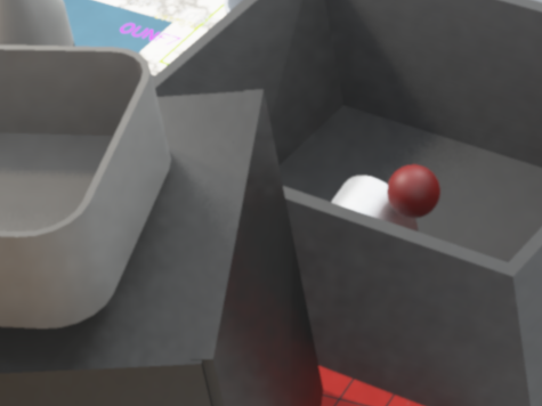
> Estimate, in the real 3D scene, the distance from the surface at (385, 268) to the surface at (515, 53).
I'd say 1 foot.
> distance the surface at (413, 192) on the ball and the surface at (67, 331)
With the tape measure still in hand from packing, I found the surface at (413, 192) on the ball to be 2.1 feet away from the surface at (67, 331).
It's 2.1 feet, as stated.
